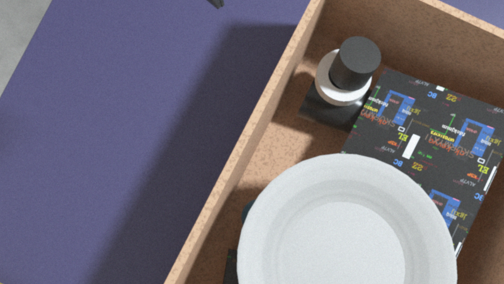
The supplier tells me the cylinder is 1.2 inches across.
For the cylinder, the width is 1.2 inches.
